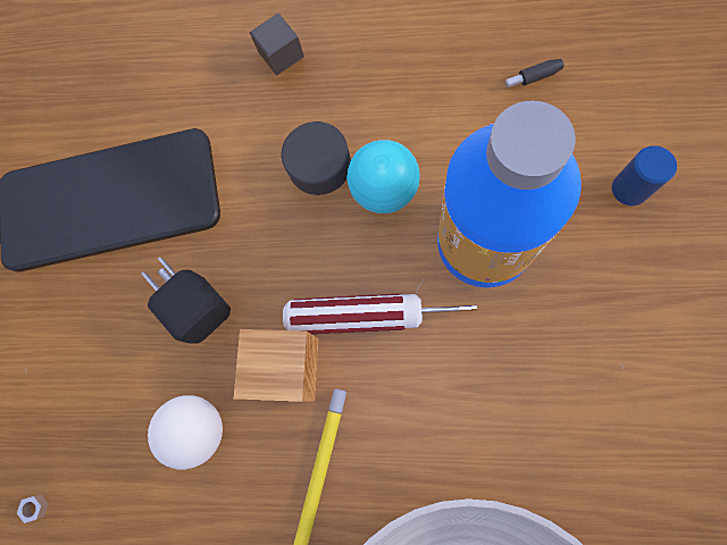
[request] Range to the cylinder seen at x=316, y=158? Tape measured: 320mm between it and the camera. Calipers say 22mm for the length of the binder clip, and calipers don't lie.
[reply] The answer is 320mm.
